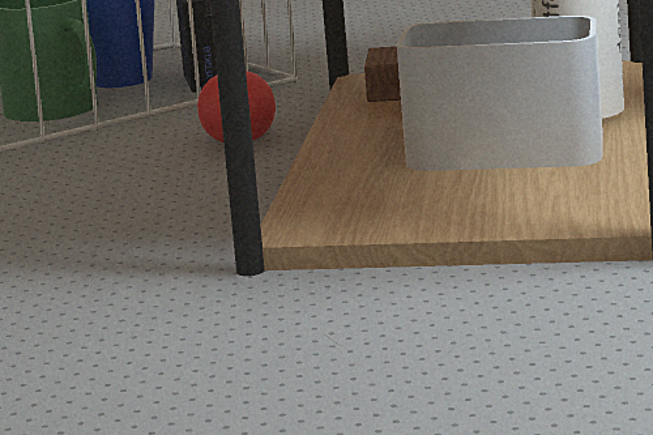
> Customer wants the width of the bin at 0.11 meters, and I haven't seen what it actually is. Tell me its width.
0.14 meters
